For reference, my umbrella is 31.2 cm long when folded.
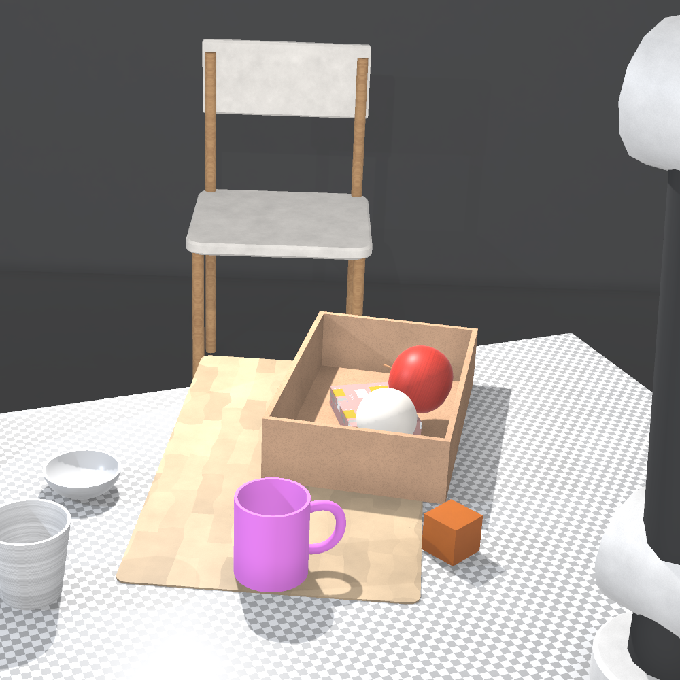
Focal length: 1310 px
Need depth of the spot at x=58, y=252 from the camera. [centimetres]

406.4

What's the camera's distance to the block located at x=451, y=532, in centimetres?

126.9

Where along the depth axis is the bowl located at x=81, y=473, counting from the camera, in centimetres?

140.6

